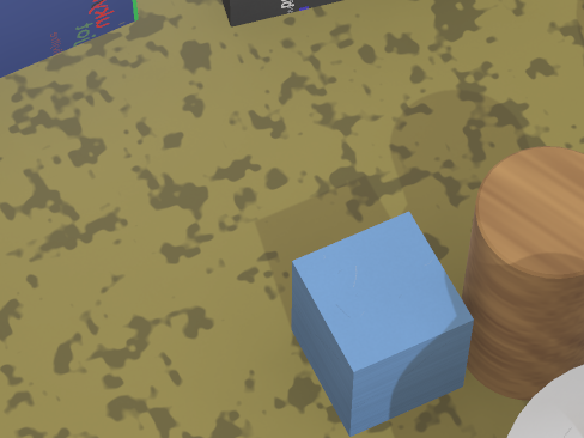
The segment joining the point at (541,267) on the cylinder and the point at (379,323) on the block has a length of 1.9 in.
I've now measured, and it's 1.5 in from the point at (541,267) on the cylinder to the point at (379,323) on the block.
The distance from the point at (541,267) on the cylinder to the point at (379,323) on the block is 1.5 in.
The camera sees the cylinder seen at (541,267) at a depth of 16.2 in.
